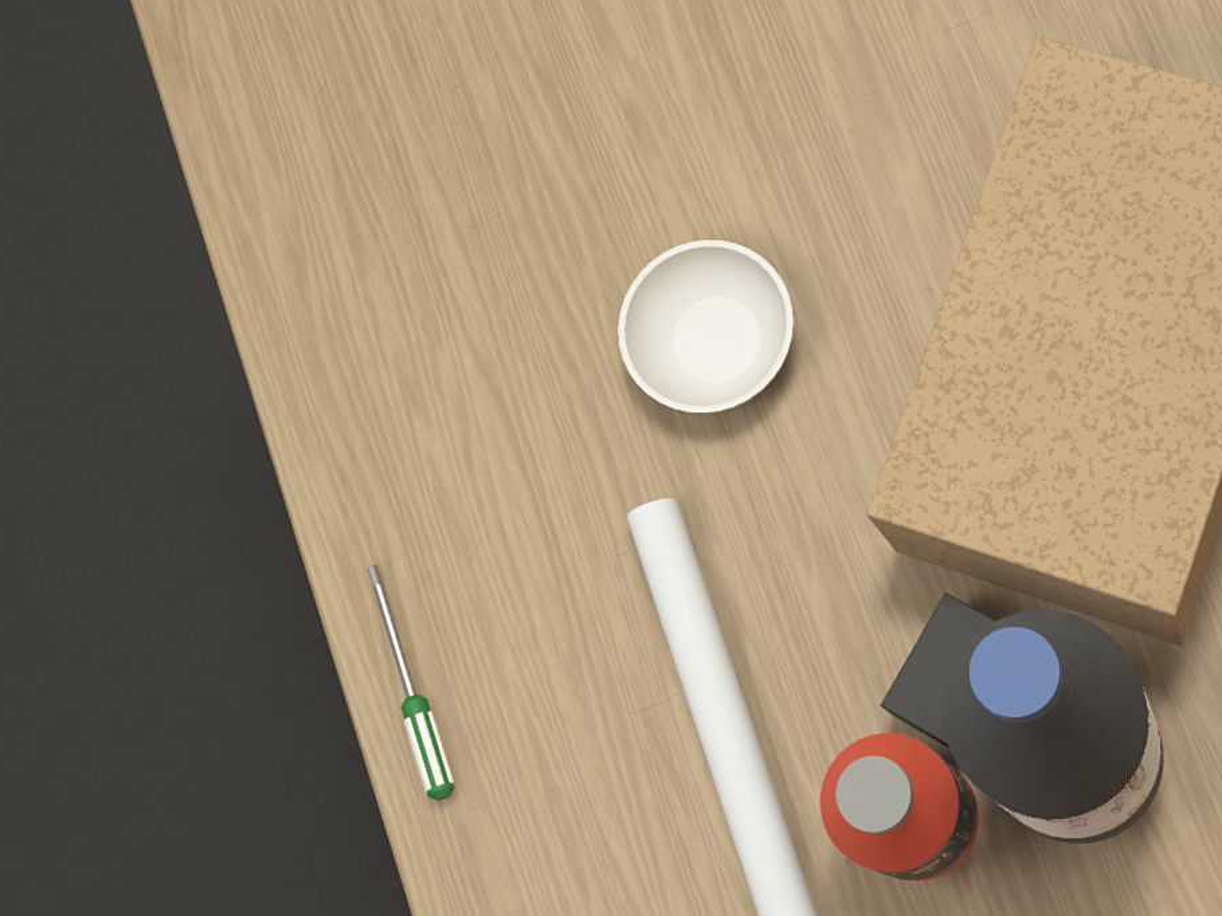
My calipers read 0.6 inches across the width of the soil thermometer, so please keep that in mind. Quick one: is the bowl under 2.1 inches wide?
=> No.
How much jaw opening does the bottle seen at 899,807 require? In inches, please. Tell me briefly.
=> I'd put it at 2.2 inches.
